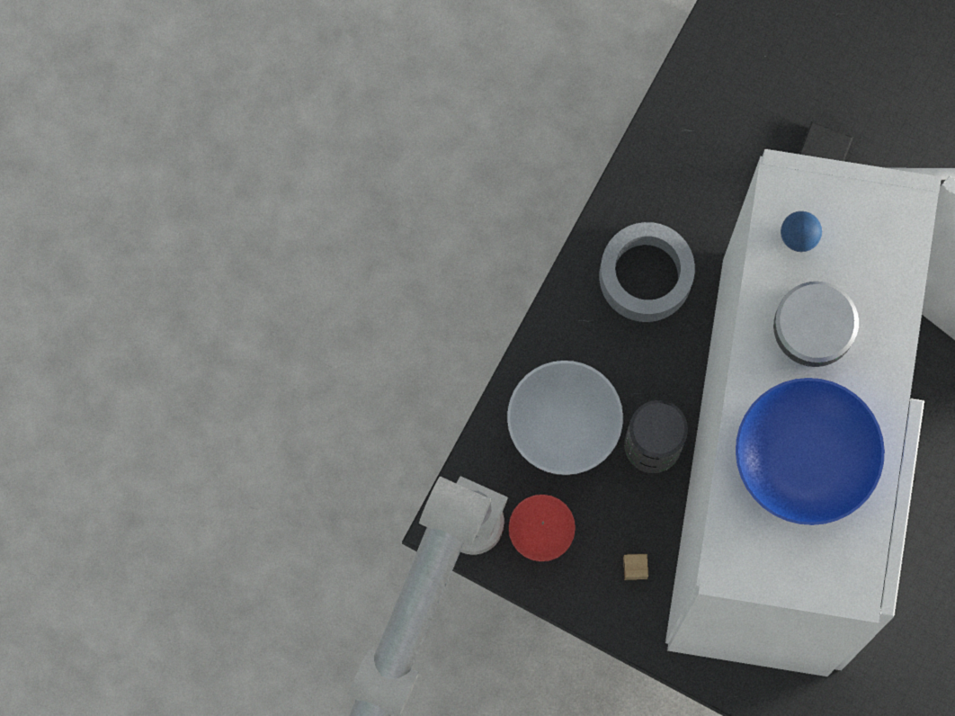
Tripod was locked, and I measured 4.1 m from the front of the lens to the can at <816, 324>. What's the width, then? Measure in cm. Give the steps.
Distance = 410.0 cm (from the question)
Edge pixels: (779, 305), (852, 342)
Size in pixels = sqrt((852 - 779)^2 + (342 - 305)^2) = 82 px
Focal length ≈ 3980 px
Physical size = distance * size in pixels / focal length = 410.0 * 82 / 3980 = 8.4 cm
